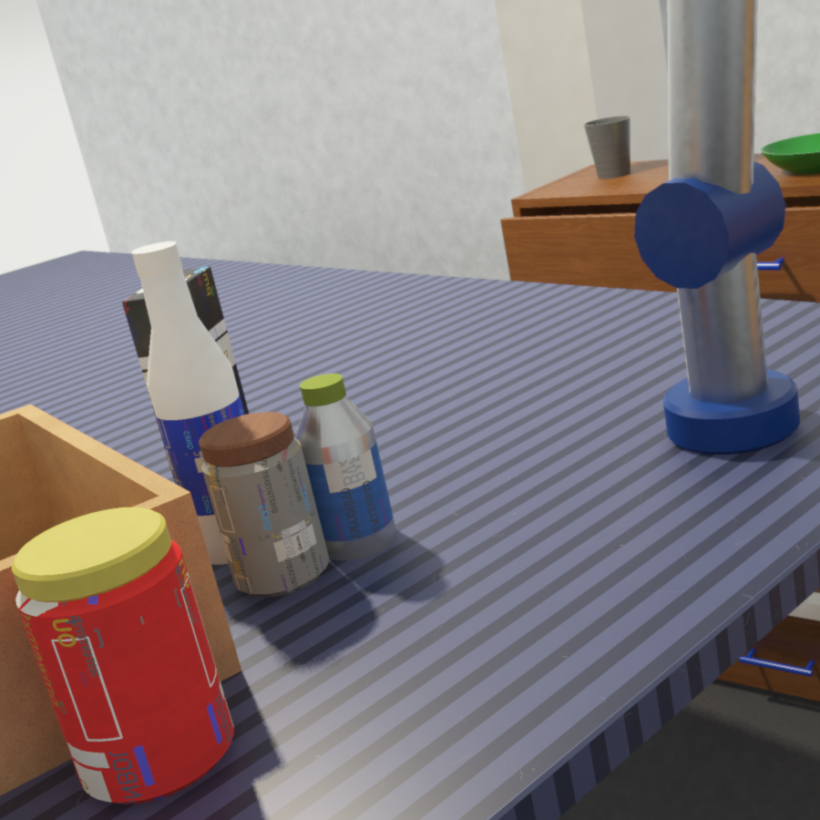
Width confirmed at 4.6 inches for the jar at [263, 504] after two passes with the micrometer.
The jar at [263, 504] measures 4.6 inches across.
